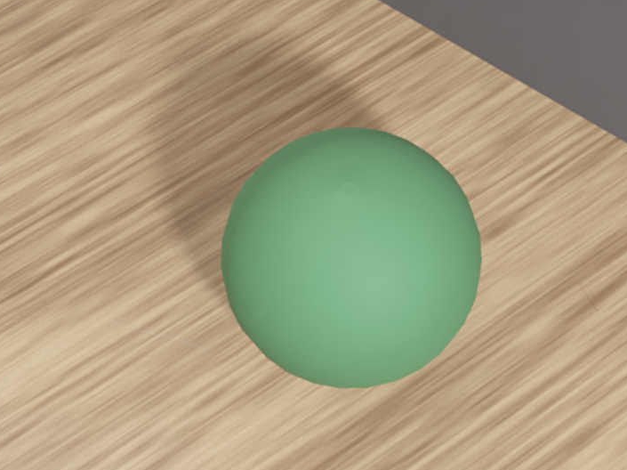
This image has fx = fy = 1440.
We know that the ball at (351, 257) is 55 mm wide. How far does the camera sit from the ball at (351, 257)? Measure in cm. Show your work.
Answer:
Real size = 5.5 cm (given)
Opposite edges: (221, 257), (481, 257)
Size in the image = 481 - 221 = 260 px
Depth = focal length × real size / size in the image = 1440 × 5.5 / 260 = 30.5 cm
